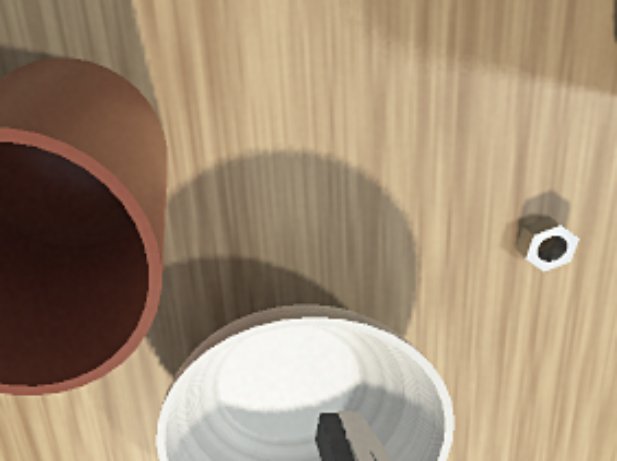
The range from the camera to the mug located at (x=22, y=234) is 22.1cm.
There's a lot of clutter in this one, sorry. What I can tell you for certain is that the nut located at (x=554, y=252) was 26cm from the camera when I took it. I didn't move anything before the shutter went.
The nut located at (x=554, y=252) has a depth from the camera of 26cm.
